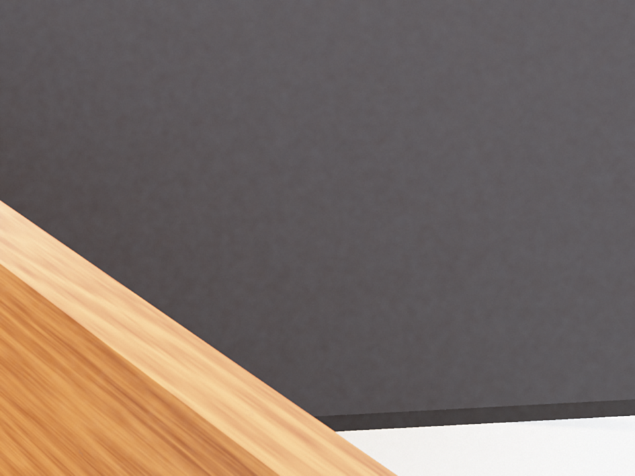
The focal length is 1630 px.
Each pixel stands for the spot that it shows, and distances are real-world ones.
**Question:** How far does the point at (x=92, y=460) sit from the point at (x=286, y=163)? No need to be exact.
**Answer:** 0.43 m

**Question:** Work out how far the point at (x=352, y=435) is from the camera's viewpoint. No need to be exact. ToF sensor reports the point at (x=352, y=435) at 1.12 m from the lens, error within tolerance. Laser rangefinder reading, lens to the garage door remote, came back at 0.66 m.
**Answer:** 1.12 m

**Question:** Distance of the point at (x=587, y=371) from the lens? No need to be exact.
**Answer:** 0.92 m

